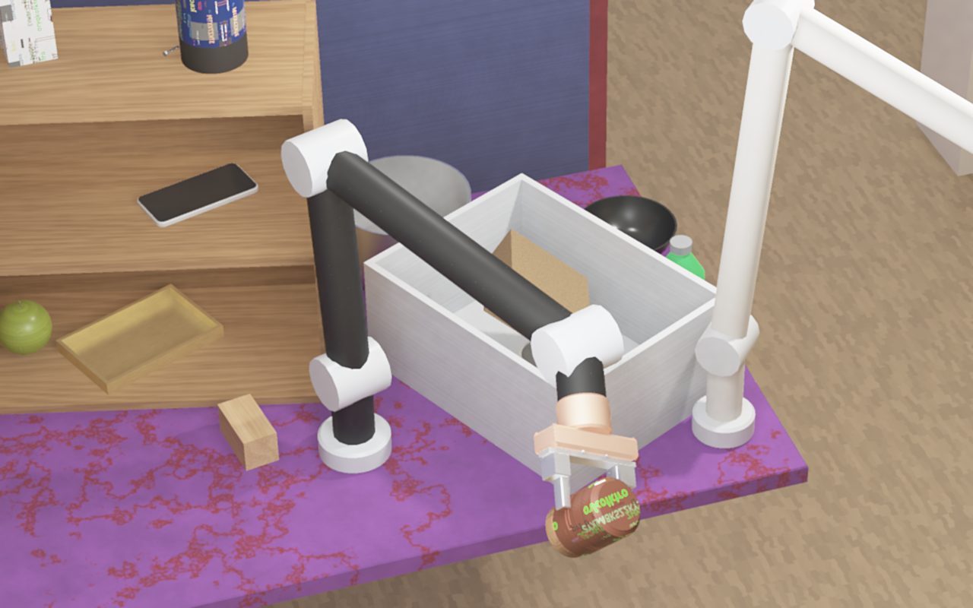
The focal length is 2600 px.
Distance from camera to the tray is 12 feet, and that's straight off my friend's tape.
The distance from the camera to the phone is 12 feet.
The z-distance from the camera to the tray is 12 feet.
